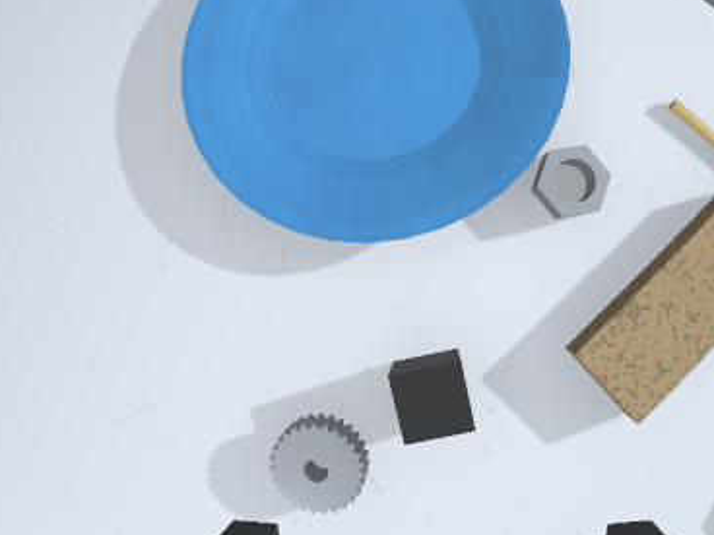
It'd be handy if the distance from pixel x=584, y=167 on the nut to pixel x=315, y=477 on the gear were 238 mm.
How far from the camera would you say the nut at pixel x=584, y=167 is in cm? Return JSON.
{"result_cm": 24.5}

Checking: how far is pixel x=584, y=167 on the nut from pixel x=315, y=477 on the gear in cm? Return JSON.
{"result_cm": 20.3}

